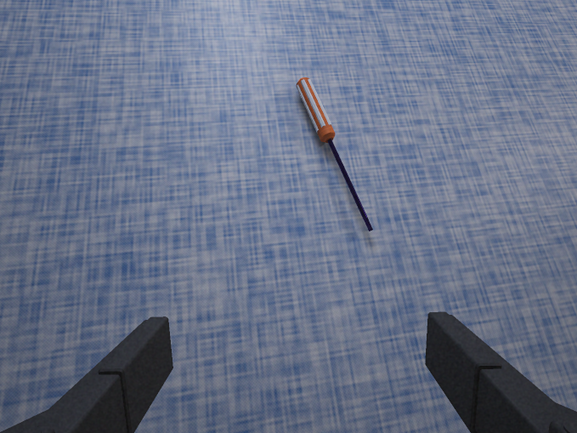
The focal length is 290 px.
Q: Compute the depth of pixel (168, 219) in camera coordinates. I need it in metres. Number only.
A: 0.211
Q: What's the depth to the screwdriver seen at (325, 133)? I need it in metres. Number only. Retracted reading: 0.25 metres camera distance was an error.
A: 0.231
